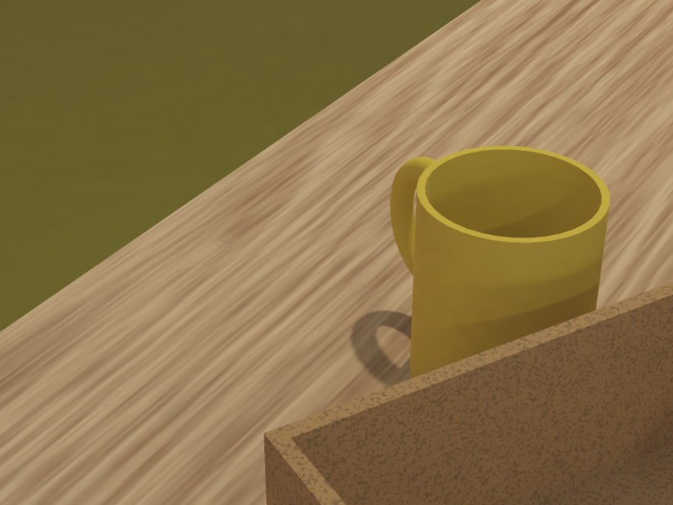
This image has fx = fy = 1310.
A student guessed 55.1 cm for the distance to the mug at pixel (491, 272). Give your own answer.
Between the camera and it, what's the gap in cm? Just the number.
46
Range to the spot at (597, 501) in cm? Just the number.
46
